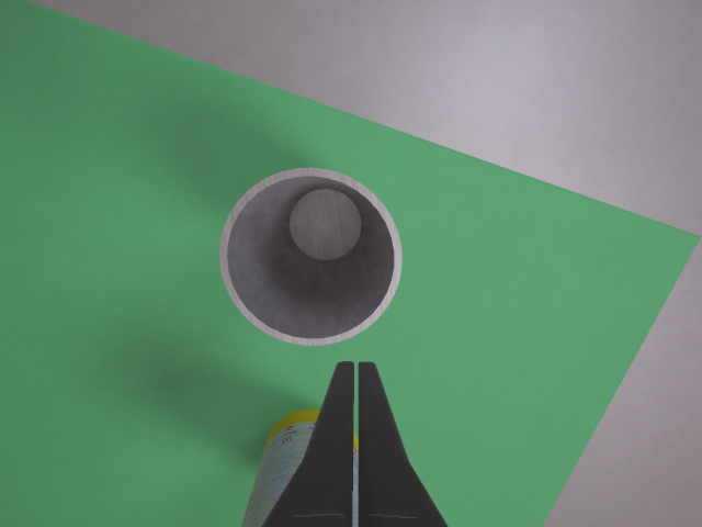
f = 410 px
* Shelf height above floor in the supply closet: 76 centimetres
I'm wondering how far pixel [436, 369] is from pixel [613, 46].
About 106.8 centimetres
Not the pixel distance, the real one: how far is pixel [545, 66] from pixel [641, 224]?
About 90.1 centimetres
